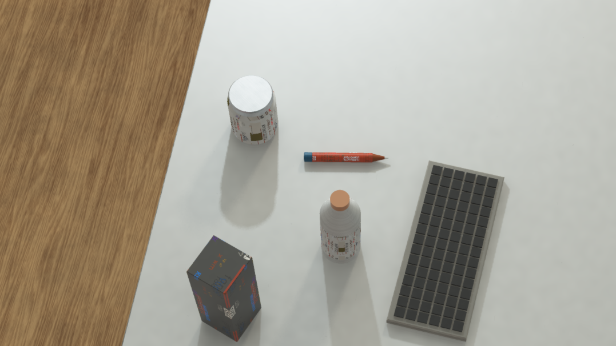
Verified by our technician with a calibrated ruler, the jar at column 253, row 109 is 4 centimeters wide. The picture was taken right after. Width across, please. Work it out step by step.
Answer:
True span = 4.0 cm, as given
There's nothing to calculate: the width is 4.0 cm.
